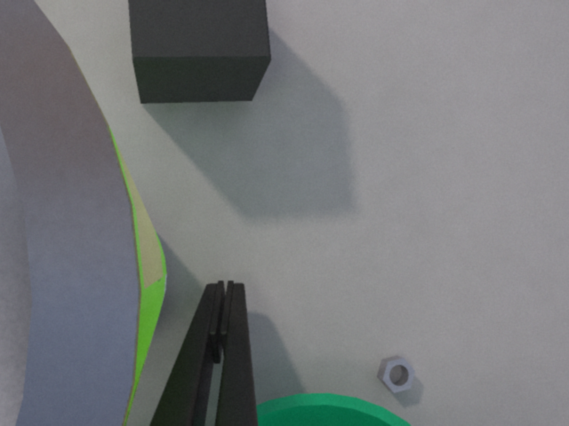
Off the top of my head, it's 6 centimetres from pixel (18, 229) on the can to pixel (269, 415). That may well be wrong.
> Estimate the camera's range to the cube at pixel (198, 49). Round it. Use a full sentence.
The camera sees the cube at pixel (198, 49) at a depth of 13 centimetres.
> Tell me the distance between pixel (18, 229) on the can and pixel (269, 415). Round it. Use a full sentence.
A string stretched from pixel (18, 229) on the can to pixel (269, 415) would measure 13 centimetres.
